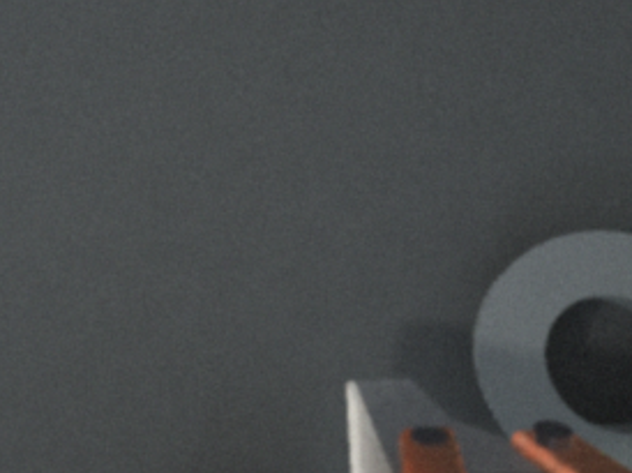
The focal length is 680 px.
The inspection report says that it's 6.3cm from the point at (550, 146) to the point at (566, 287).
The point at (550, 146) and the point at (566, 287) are 6.3cm apart.
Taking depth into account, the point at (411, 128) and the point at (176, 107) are 11cm apart.
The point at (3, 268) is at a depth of 32cm.
